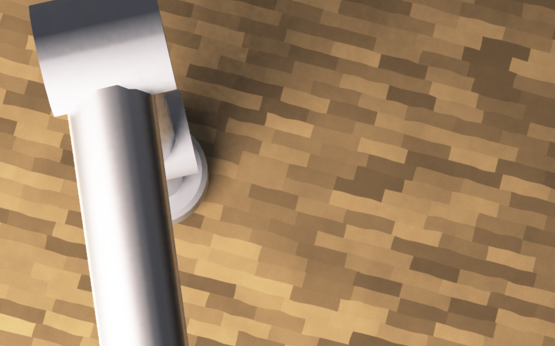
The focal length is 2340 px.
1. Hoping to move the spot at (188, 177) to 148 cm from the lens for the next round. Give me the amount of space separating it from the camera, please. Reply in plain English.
179 cm from the camera.
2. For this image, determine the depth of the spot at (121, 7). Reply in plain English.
Its depth is about 120 cm.
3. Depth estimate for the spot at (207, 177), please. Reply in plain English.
Around 180 cm.
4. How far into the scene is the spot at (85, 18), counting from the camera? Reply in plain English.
Looks like 120 cm.
